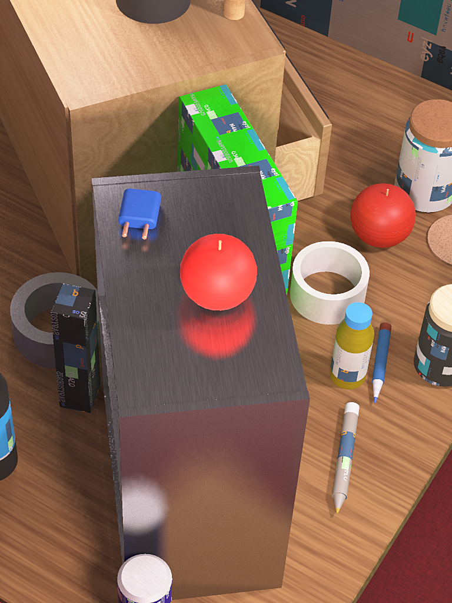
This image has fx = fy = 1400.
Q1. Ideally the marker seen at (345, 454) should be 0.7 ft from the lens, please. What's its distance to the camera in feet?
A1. It's 5.2 ft away.

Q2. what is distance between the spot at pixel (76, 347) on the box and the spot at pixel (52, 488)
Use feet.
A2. It's about 0.5 ft.

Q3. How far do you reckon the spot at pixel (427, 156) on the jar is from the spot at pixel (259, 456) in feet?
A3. Looks like 2 ft.

